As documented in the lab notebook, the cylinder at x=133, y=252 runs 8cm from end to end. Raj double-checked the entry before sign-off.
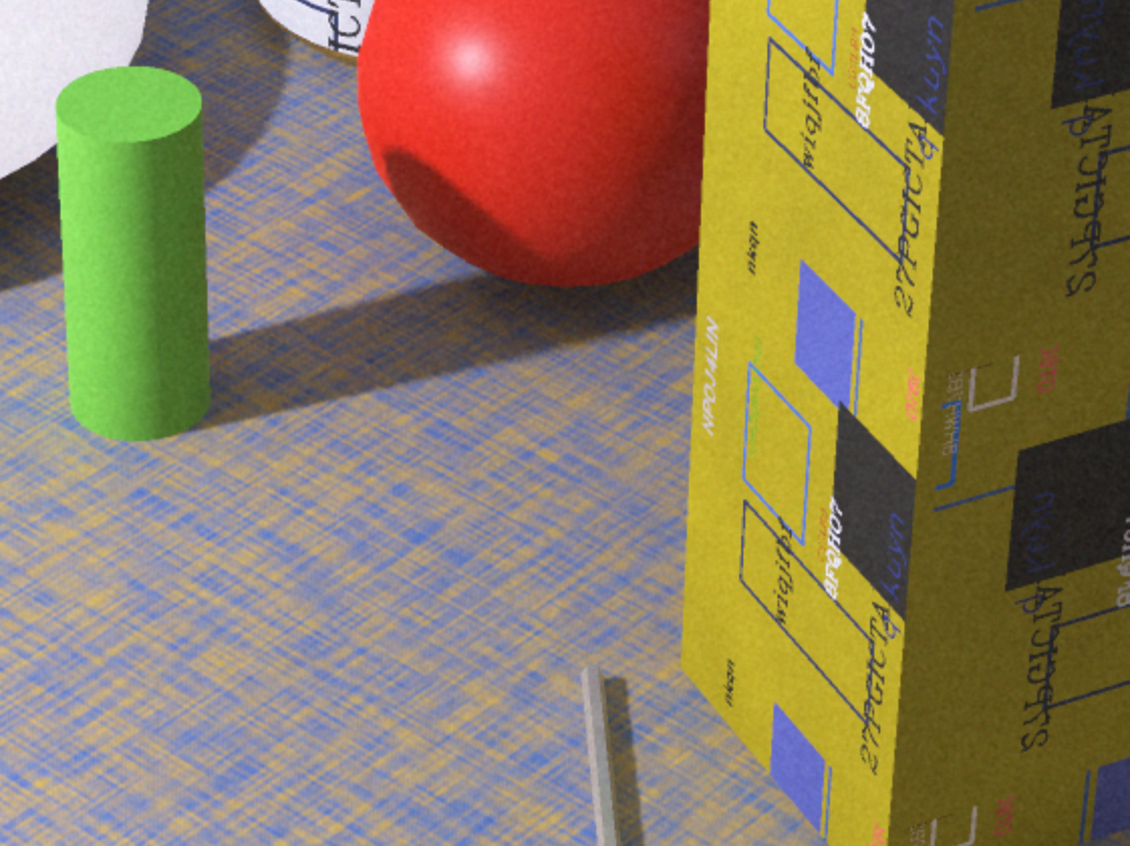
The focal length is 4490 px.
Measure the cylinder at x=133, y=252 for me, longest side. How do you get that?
Physical size ~ 8.0 cm (your figure)
Answer: 8.0 cm
